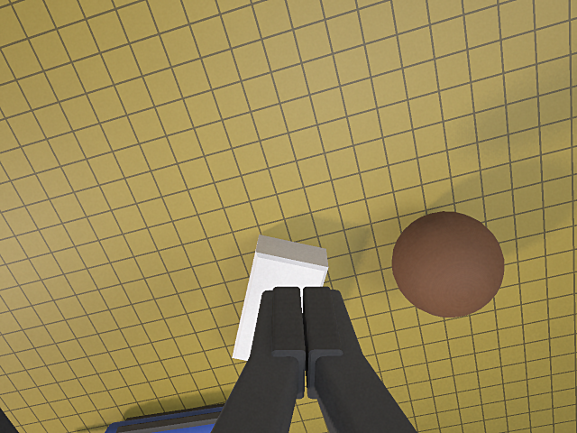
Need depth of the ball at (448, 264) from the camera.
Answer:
141 millimeters
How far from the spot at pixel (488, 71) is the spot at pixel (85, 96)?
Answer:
148 millimeters
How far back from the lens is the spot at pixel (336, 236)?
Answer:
178 millimeters
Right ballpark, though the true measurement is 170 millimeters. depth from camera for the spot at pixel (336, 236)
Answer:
170 millimeters
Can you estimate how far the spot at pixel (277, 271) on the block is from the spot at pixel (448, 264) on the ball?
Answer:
60 millimeters
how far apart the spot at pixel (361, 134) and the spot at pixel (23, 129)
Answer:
125 millimeters
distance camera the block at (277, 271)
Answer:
157 millimeters
